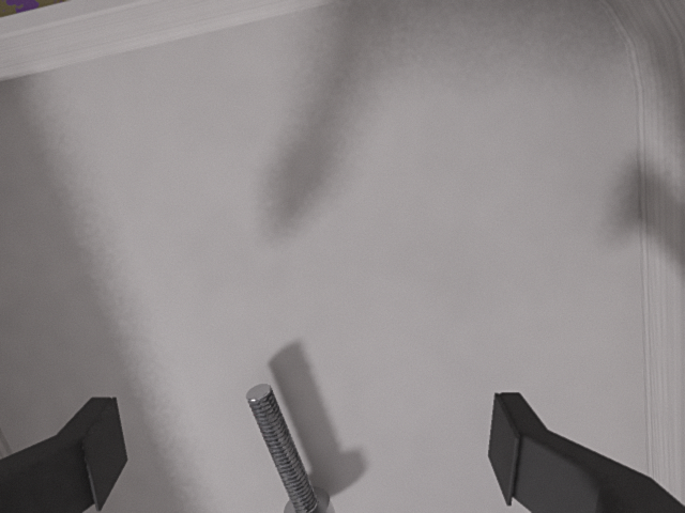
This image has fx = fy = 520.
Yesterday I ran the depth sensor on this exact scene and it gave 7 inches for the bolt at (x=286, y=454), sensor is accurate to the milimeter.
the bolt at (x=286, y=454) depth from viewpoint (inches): 7
